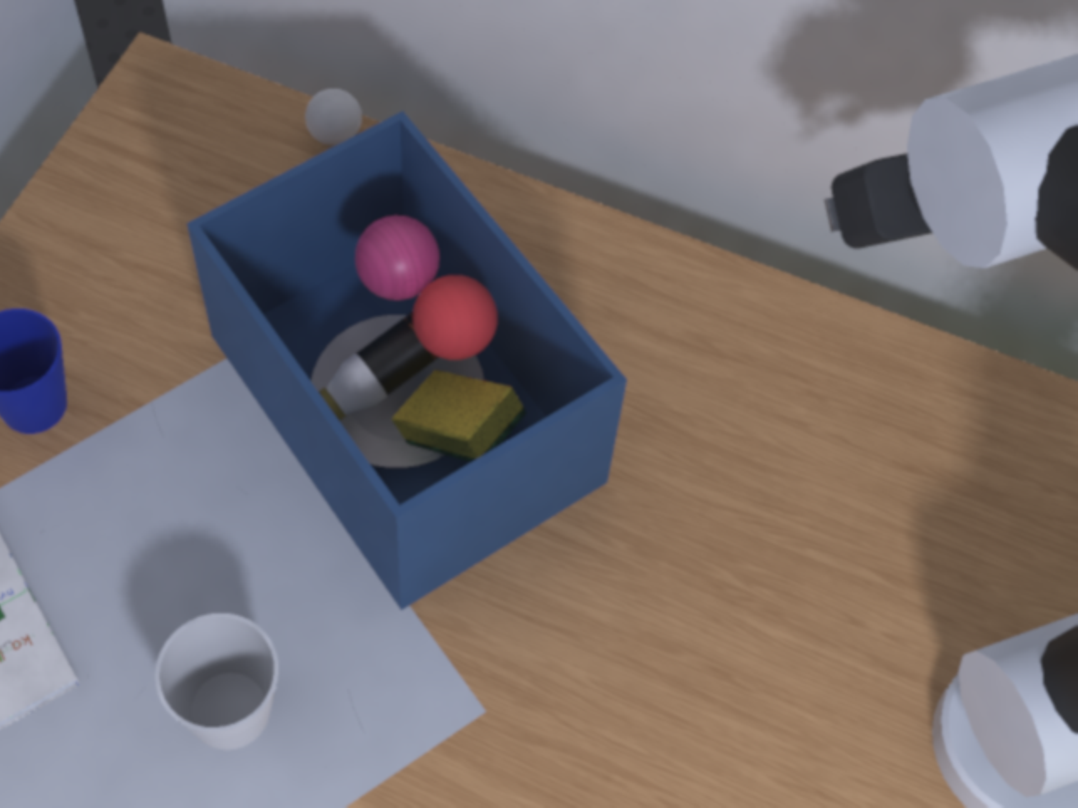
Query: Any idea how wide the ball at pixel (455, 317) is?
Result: 0.2ft
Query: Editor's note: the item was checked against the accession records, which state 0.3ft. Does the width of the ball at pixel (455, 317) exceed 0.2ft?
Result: Yes
